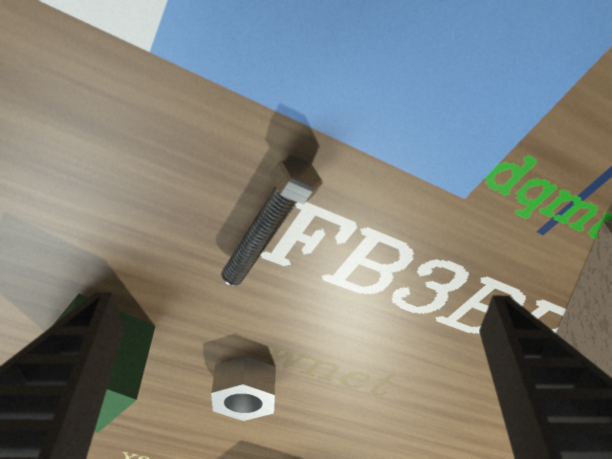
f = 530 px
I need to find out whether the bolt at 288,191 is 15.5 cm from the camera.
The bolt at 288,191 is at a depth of 14.3 cm.
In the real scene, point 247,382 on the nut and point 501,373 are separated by 12.4 cm, point to point.
